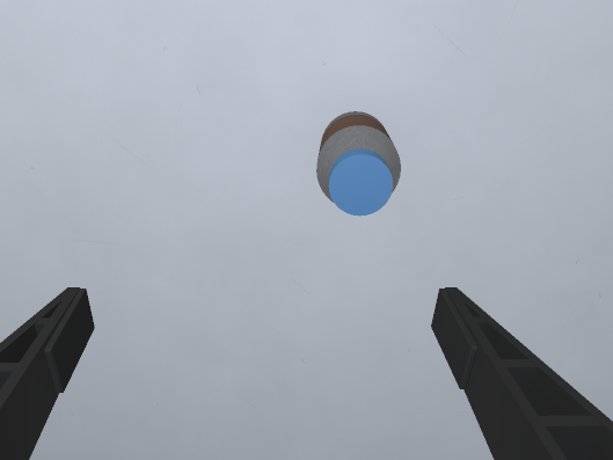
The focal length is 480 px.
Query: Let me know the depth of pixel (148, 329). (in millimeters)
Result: 380
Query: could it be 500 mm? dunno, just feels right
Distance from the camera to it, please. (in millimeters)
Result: 380
